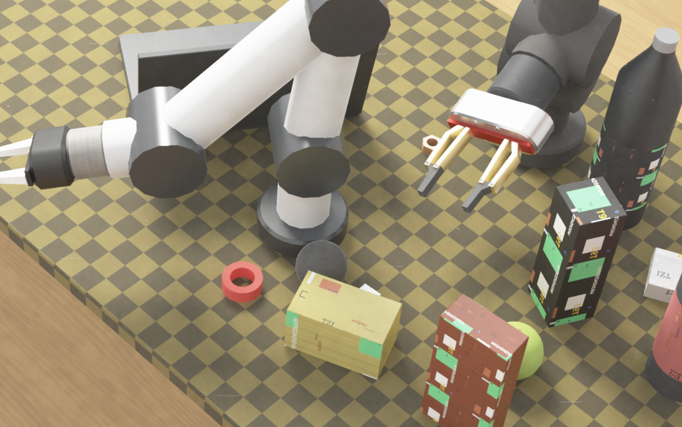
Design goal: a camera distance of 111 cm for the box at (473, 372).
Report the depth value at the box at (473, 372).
Roughly 155 cm.
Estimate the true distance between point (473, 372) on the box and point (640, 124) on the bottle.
Roughly 42 cm.
